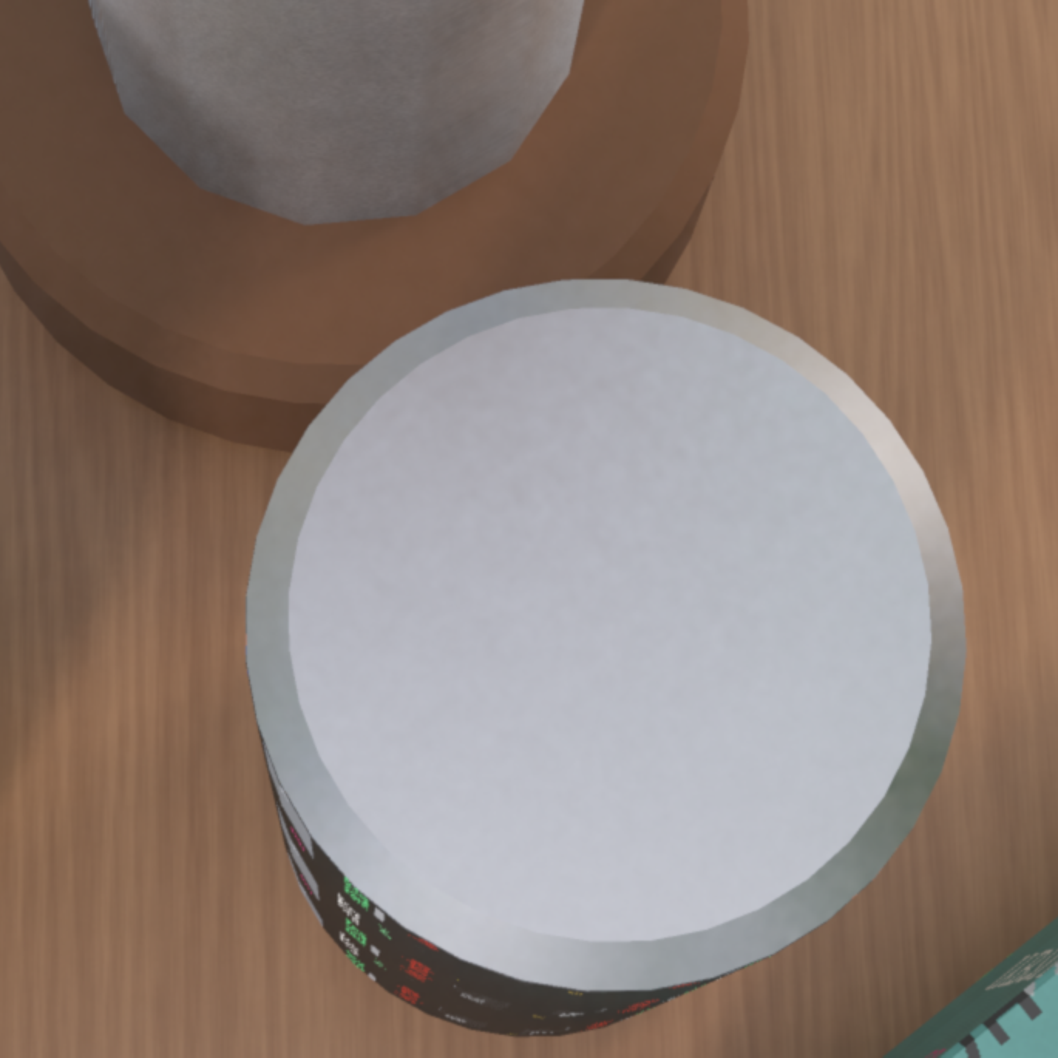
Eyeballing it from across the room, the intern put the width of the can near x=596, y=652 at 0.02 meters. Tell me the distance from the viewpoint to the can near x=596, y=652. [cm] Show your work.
Actual size ≈ 6.6 cm
Edges: (267, 766), (941, 513)
Size in pixels = √((941 − 267)² + (766 − 513)²) = 720 px
Focal length ≈ 2820 px
Distance from the camera = focal length × actual size ÷ size in pixels = 2820 × 6.6 ÷ 720 = 25.9 cm
